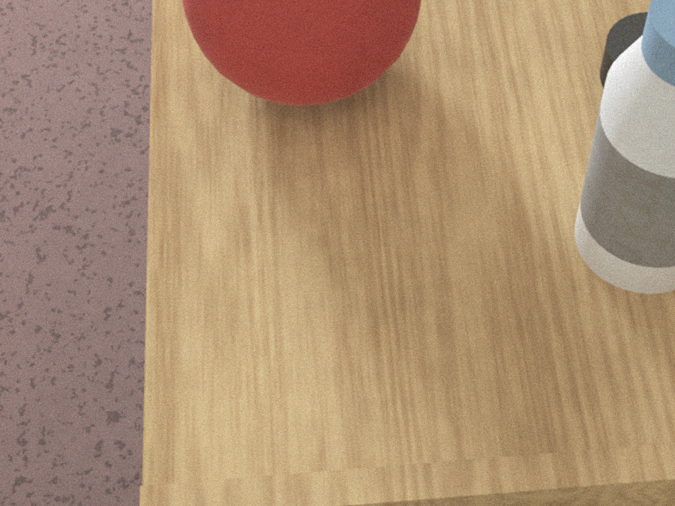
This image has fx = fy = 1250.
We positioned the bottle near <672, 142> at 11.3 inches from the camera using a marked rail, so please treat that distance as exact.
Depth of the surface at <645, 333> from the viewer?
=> ~13 inches
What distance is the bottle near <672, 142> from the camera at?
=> 11.3 inches
